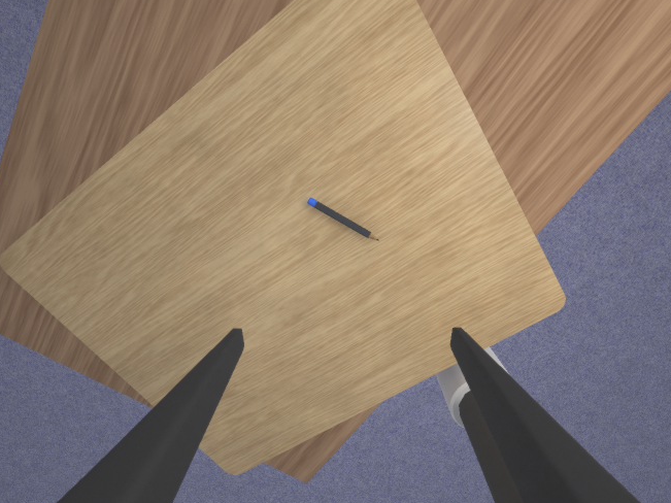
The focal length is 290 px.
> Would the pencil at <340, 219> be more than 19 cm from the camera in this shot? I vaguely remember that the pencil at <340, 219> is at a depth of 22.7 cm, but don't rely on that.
yes
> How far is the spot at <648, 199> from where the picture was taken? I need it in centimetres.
115.5 cm
